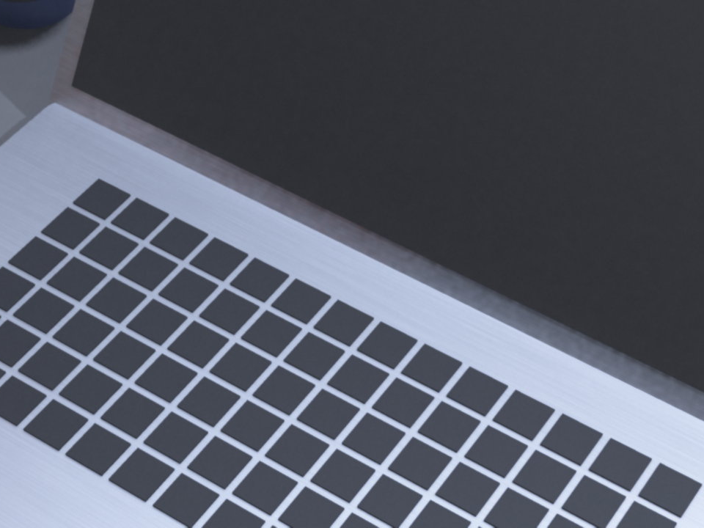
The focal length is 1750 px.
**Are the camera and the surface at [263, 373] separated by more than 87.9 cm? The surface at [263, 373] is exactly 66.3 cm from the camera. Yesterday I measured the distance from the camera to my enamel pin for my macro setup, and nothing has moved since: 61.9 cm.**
Nope

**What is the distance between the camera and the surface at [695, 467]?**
Around 63.5 cm

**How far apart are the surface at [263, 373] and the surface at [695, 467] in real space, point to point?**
Around 16.3 cm

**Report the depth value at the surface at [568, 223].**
Around 66.1 cm

